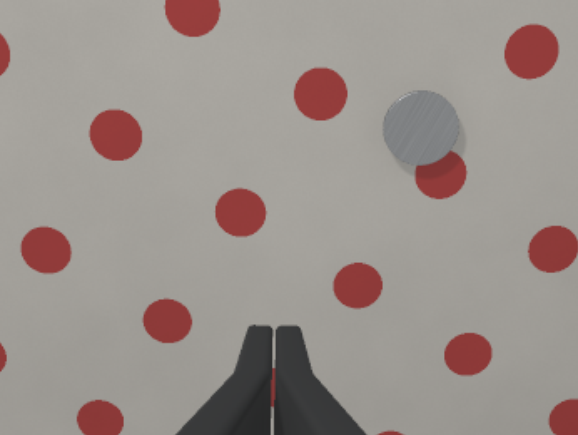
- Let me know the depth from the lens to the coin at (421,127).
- 0.21 m.
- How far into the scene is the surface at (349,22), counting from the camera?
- 0.21 m.
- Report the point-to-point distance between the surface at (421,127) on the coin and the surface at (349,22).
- 0.04 m.
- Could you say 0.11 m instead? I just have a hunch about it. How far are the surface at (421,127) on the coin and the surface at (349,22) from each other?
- 0.04 m.
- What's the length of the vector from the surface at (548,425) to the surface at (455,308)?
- 0.06 m.
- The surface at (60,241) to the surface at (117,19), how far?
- 0.07 m.
